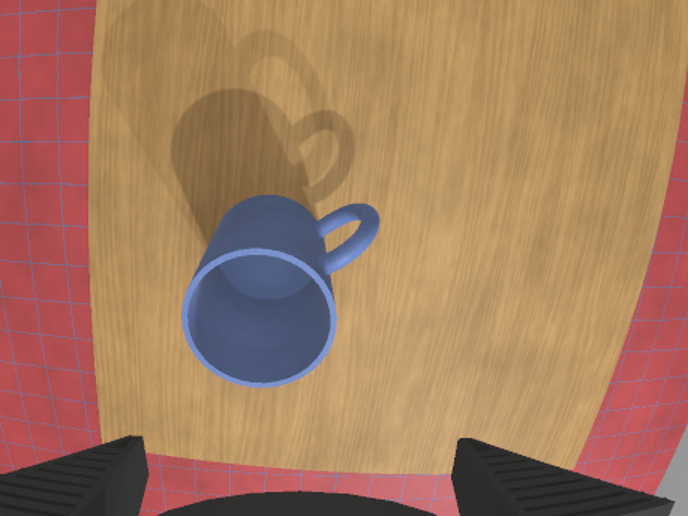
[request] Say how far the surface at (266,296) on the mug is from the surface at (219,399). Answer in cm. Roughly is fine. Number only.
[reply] 10
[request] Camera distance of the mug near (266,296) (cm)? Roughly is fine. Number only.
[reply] 36
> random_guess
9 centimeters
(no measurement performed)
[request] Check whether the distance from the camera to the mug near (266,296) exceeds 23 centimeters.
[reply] yes
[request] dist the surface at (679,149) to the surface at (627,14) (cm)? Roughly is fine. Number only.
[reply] 11
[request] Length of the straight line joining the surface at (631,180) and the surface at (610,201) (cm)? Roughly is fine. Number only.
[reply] 2
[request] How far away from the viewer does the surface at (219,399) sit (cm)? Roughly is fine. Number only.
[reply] 39
